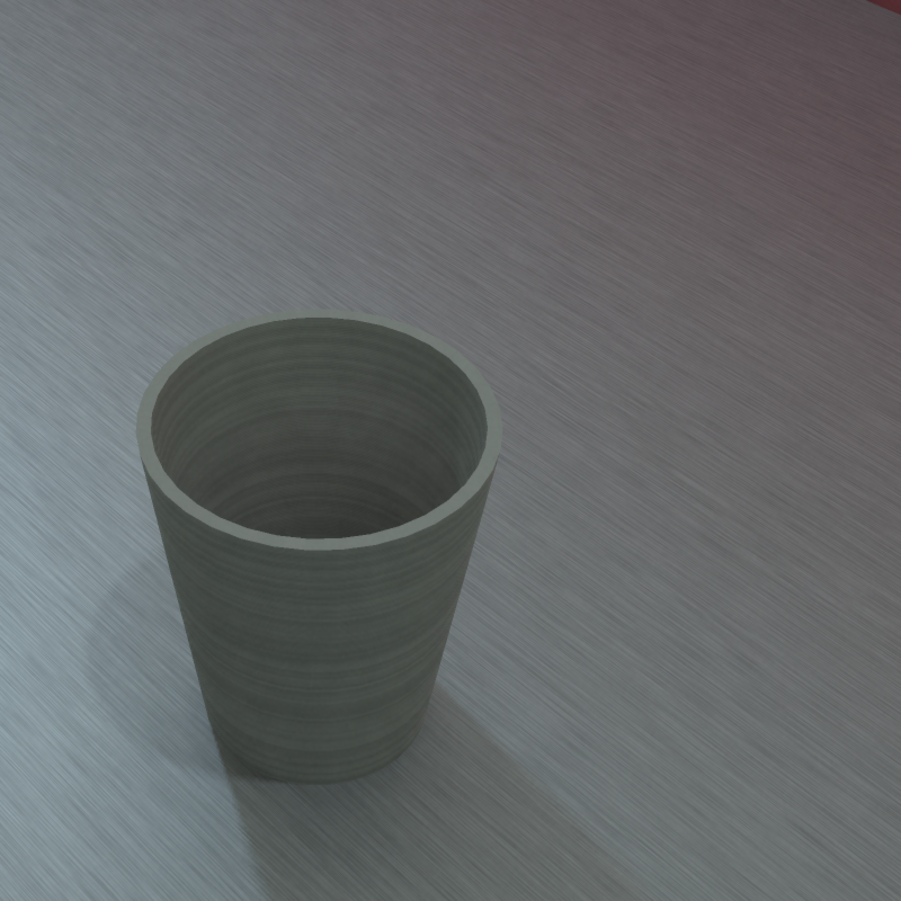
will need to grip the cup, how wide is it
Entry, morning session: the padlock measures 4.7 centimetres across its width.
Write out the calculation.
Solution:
Depth ≈ 35.9 cm
Opposite edges: (151, 497), (462, 585)
Apparent span = √((462 - 151)² + (585 - 497)²) = 323 px
Focal length ≈ 1800 px
Physical span = depth × apparent span / focal length = 35.9 × 323 / 1800 = 6.4 cm
